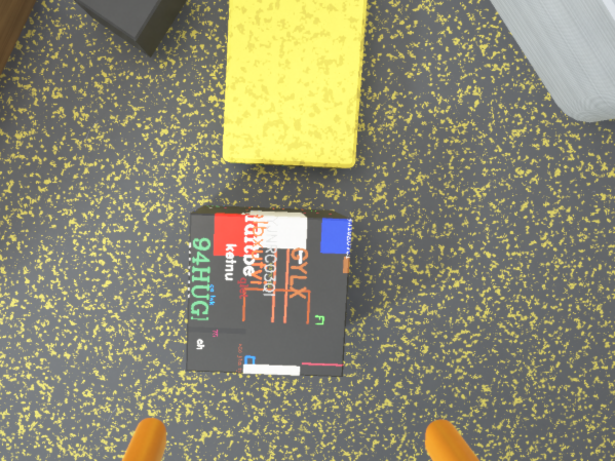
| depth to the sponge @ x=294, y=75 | 264 mm |
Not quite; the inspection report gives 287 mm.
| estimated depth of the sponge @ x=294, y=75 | 287 mm |
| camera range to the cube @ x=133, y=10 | 270 mm |
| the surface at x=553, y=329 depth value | 355 mm |
